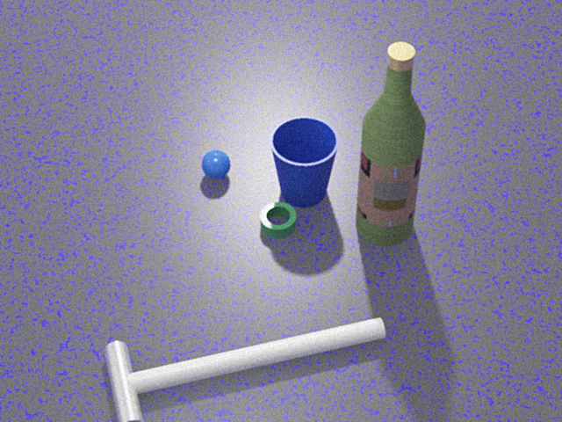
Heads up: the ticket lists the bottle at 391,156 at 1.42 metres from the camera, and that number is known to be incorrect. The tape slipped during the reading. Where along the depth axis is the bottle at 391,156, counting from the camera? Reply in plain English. Depth: 1.37 metres.
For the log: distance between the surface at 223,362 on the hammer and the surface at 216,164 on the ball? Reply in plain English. Just about 0.31 metres.
